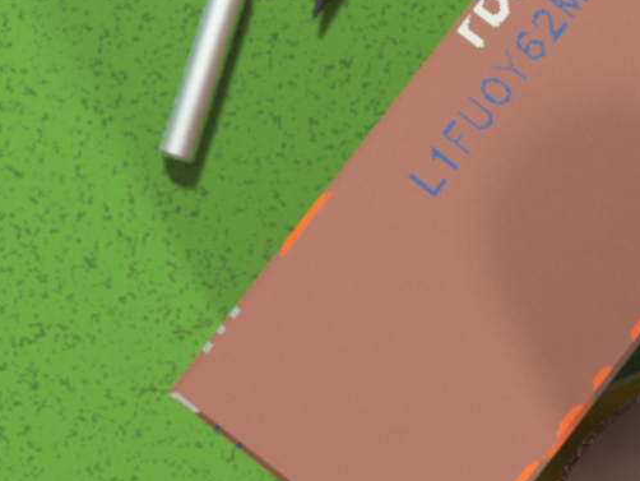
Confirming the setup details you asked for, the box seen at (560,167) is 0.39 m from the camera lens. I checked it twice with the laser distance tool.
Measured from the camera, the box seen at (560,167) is 0.39 m away.
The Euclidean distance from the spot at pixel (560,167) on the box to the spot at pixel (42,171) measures 0.201 m.
